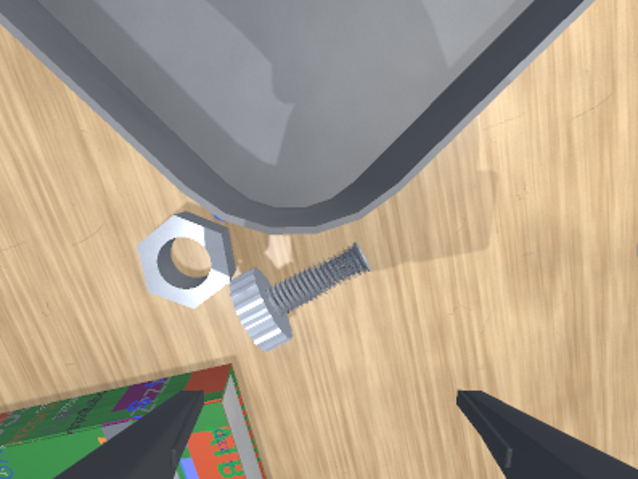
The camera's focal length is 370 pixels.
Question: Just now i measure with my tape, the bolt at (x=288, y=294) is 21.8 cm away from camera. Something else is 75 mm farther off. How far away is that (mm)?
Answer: 293

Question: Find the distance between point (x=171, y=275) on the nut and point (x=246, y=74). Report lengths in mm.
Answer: 130

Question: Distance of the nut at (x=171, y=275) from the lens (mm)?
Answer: 226

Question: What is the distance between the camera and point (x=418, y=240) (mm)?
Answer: 253

